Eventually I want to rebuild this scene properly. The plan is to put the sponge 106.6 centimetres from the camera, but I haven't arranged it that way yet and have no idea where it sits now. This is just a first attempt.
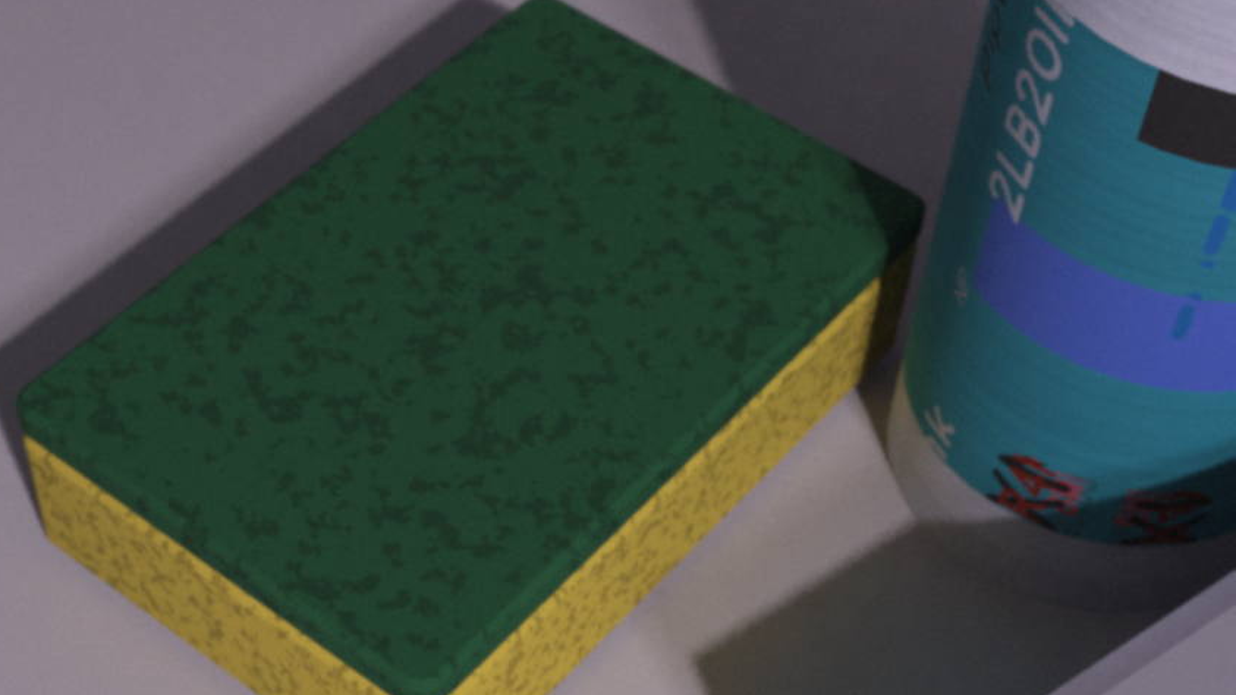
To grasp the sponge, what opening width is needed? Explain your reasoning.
Depth ≈ 30.7 cm
Opposite edges: (293, 178), (679, 562)
Span in the image = √((679 − 293)² + (562 − 178)²) = 544 px
Focal length ≈ 2230 px
Real span = depth × span in the image / focal length = 30.7 × 544 / 2230 = 7.5 cm
